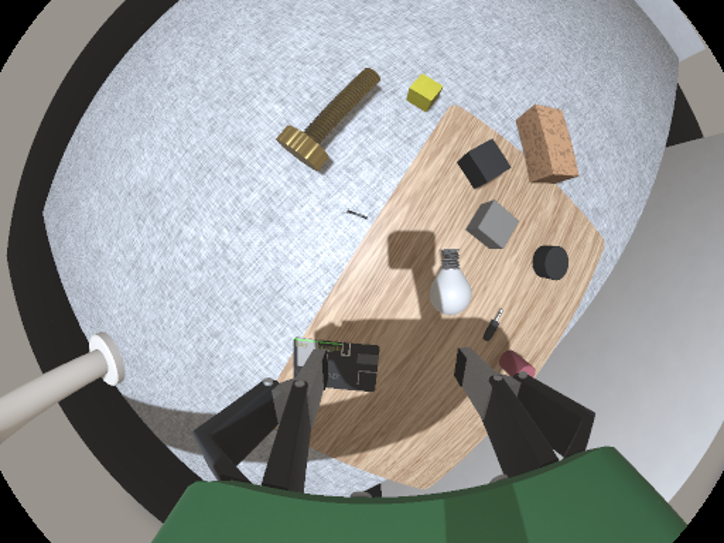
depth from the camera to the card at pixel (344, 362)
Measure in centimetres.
The card at pixel (344, 362) has a depth from the camera of 24.4 cm.
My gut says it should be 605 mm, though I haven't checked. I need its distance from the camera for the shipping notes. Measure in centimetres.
In camera coordinates, the card at pixel (344, 362) has a depth of 24.4 cm.
